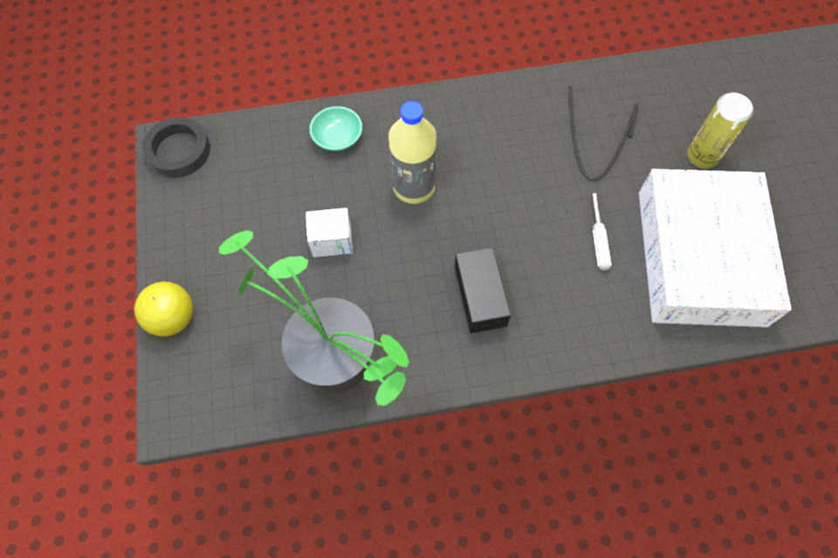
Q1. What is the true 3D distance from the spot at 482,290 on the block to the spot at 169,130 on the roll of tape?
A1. 604 mm

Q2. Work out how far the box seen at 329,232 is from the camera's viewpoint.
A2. 1000 mm

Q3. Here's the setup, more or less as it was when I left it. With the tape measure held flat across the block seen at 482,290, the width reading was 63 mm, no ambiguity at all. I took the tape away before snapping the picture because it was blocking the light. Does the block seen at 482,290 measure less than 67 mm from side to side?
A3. yes

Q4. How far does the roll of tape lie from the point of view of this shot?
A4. 1140 mm

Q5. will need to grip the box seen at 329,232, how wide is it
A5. 64 mm

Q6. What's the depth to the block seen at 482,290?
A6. 975 mm

